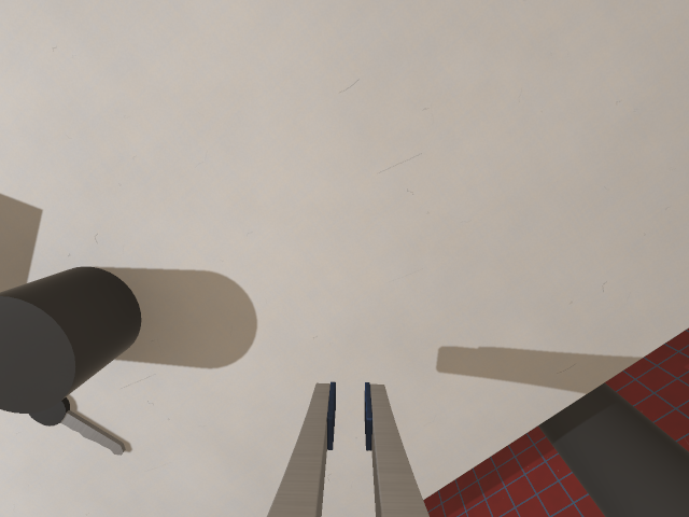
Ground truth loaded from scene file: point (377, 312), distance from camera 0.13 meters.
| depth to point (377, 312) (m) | 0.13 |
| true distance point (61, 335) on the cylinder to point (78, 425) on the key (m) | 0.06 |
